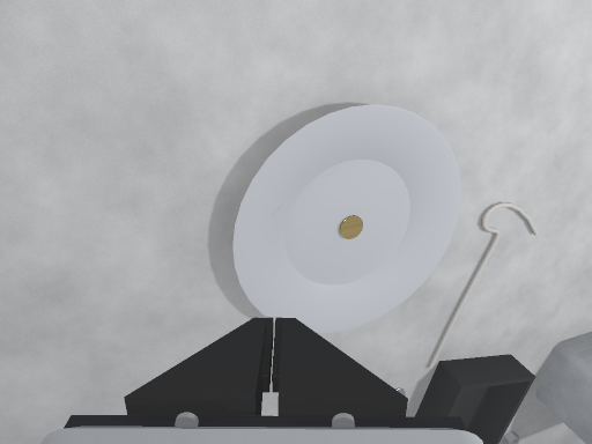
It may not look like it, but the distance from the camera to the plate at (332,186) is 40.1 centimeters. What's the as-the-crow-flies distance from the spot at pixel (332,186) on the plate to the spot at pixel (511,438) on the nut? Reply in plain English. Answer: Between the spot at pixel (332,186) on the plate and the spot at pixel (511,438) on the nut, the distance is 62.6 centimeters.
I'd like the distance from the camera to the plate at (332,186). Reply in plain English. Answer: Relative to the camera, the plate at (332,186) sits at a depth of 40.1 centimeters.
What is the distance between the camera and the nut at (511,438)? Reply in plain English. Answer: The nut at (511,438) sits 74.2 centimeters from the camera.
